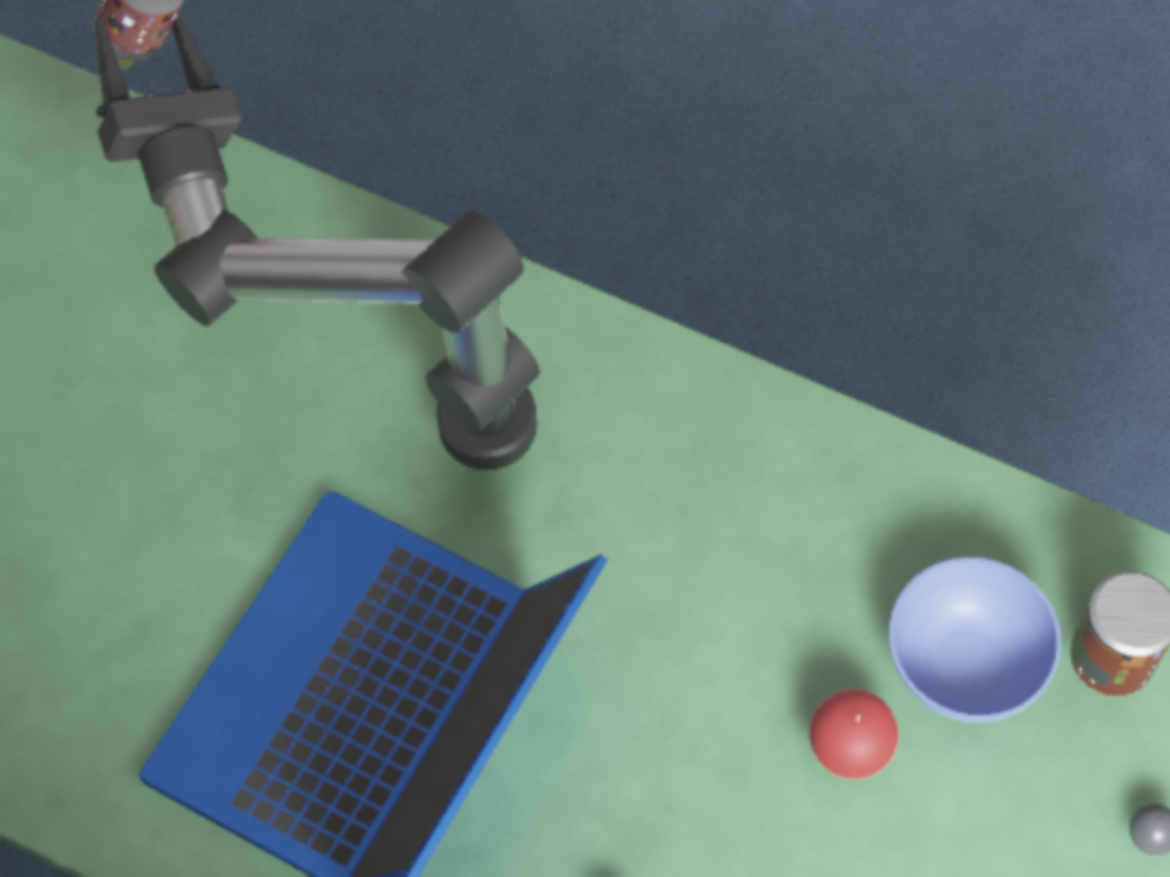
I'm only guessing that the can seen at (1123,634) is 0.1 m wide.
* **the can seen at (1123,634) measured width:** 0.07 m
